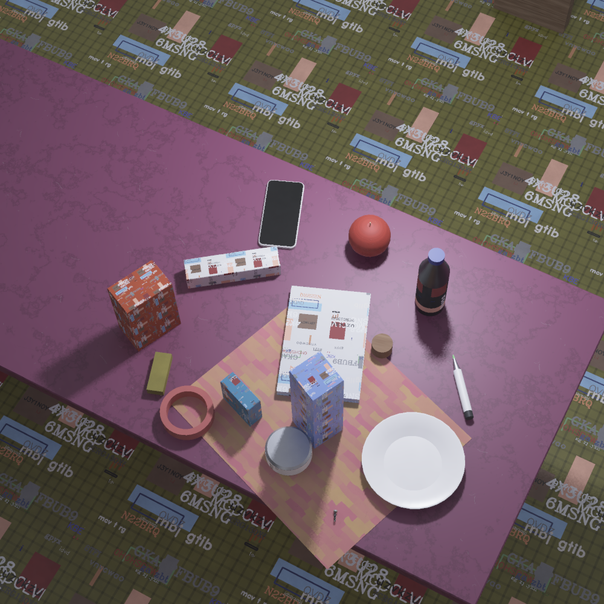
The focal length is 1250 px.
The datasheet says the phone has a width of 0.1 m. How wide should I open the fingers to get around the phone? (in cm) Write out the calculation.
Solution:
True span = 10.0 cm (as stated)
No estimate is needed, so the answer is 10.0 cm.
